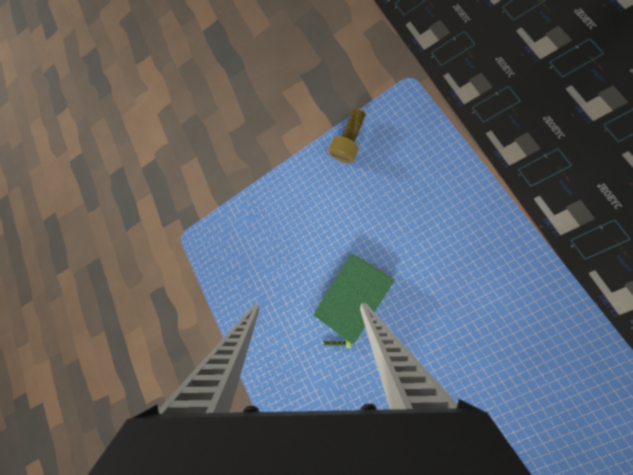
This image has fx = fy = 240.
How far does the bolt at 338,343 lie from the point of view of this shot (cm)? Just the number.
31.3
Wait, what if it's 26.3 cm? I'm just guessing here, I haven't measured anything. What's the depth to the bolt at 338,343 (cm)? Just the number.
31.3
